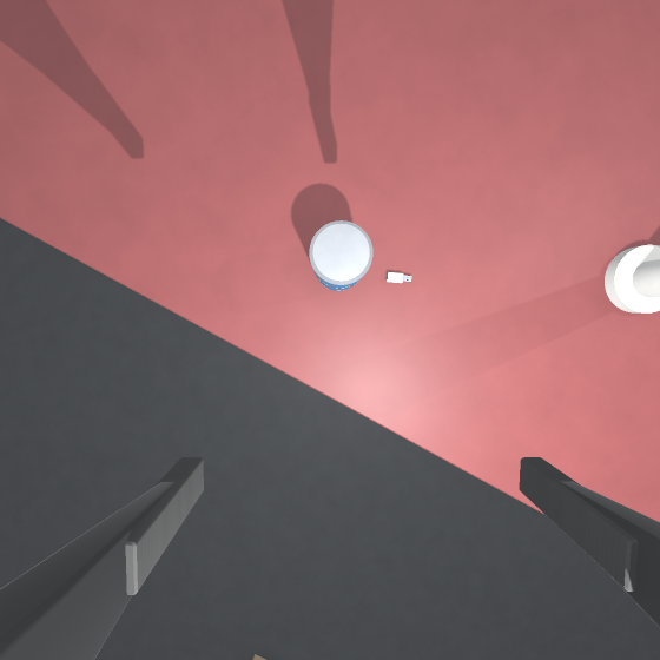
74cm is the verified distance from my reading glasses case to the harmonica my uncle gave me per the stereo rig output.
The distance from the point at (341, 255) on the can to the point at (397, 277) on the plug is 13.8cm.
